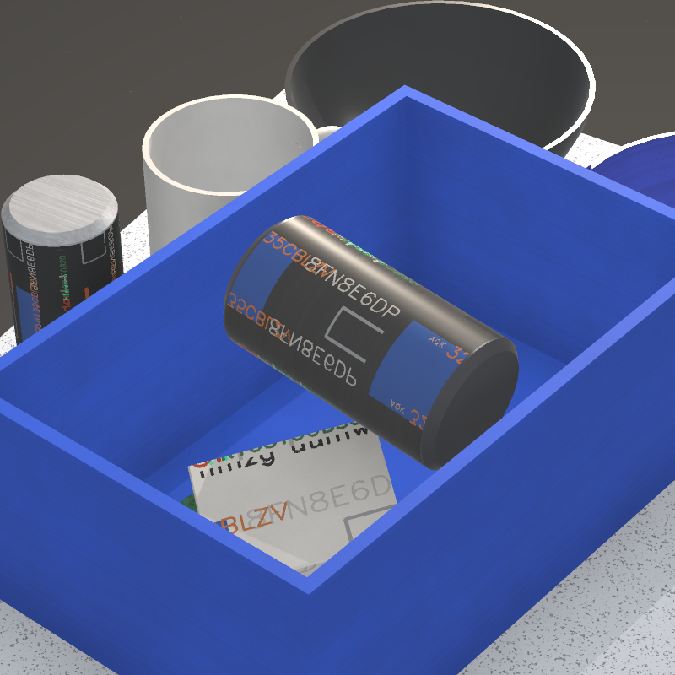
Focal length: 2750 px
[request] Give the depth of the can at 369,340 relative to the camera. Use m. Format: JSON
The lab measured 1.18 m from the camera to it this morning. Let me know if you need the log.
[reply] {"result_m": 1.18}
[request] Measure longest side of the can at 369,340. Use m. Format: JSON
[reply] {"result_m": 0.13}
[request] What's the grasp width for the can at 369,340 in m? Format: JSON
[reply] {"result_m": 0.07}
